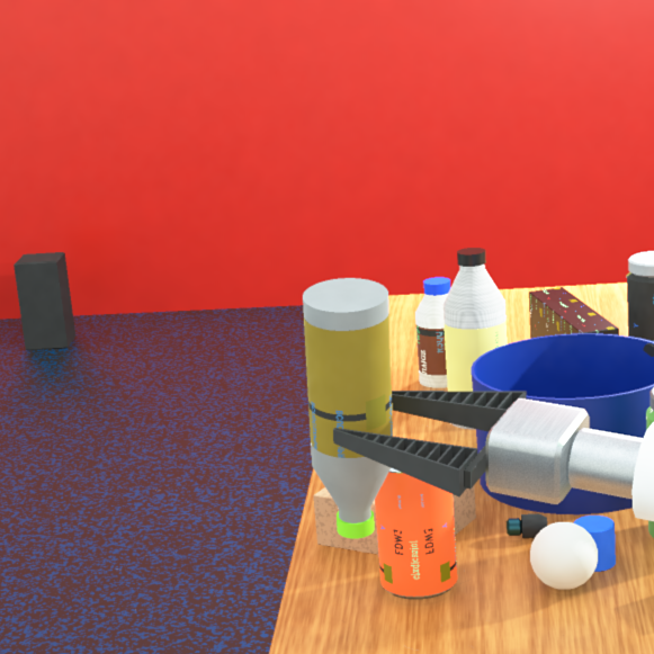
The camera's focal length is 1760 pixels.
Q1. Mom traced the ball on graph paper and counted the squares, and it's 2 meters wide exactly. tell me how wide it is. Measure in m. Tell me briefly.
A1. I think there's been a mix-up: it looks like 0.05 meters, not 2 meters.

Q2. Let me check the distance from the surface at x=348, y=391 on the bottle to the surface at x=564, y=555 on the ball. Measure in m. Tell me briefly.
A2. 0.26 meters or so.

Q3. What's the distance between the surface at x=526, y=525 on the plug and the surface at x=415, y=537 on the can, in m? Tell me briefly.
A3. About 0.15 meters.

